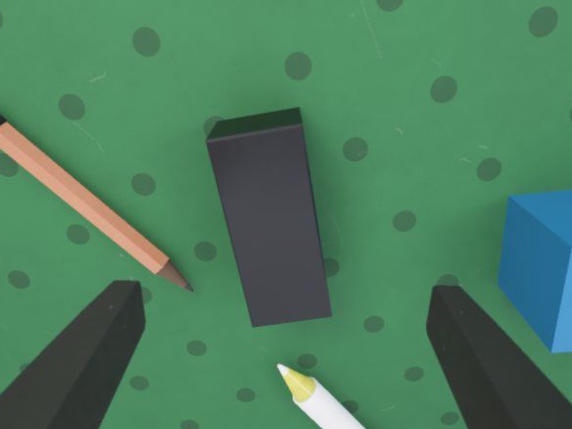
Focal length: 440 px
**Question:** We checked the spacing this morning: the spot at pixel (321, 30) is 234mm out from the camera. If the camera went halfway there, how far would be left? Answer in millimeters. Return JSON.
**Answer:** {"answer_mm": 117}

